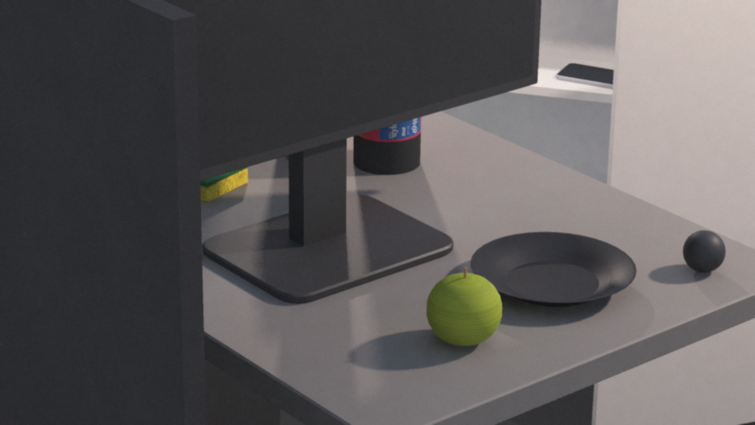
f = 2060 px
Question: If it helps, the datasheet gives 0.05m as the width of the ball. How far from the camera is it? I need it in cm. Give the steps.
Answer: Real span: about 5.0 cm (your figure)
Edge pixels: (682, 251), (725, 251)
Span in the image = 725 - 682 = 43 px
Depth = focal length * real span / span in the image = 2060 * 5.0 / 43 = 239.5 cm
